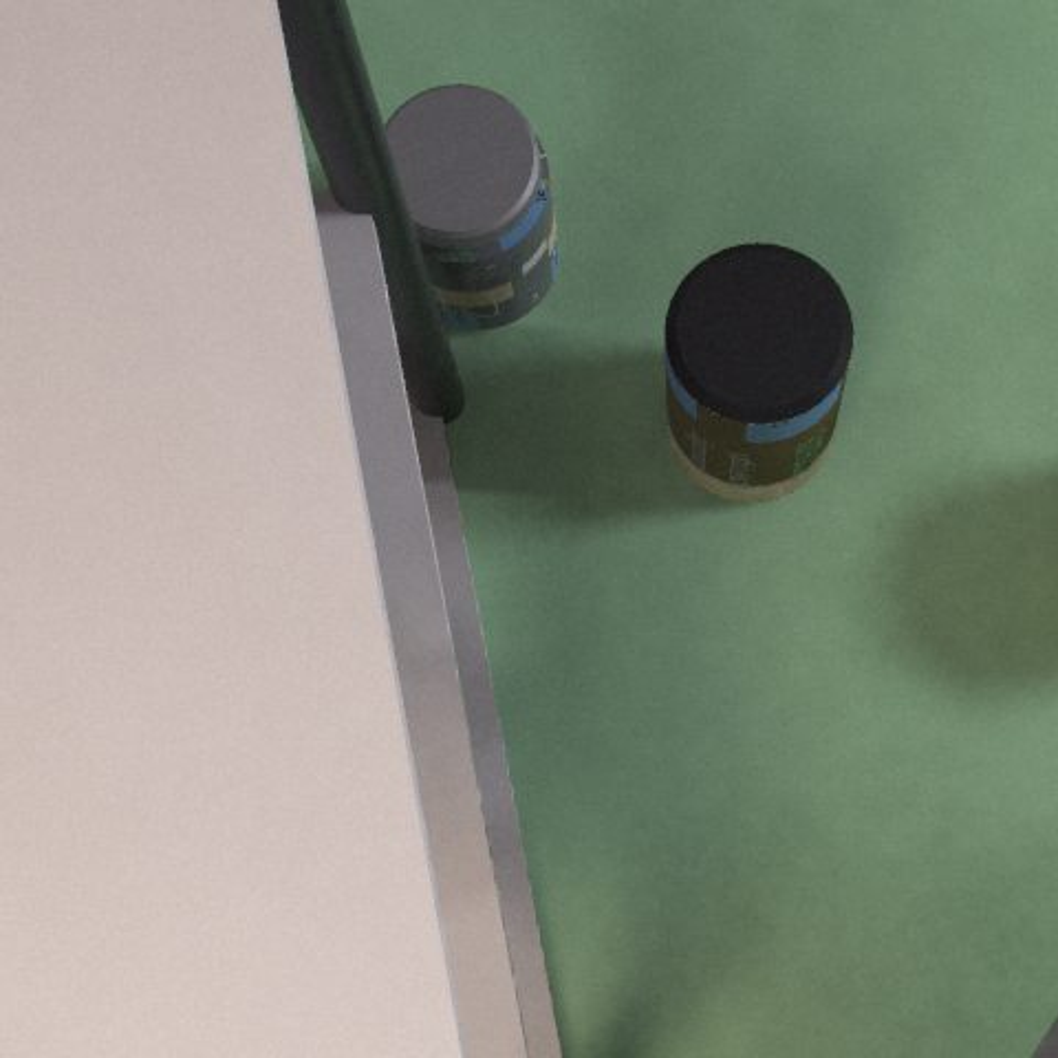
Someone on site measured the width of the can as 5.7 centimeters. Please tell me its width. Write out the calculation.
Real size ≈ 5.7 cm (from the question)
No estimate is needed, so the answer is 5.7 cm.
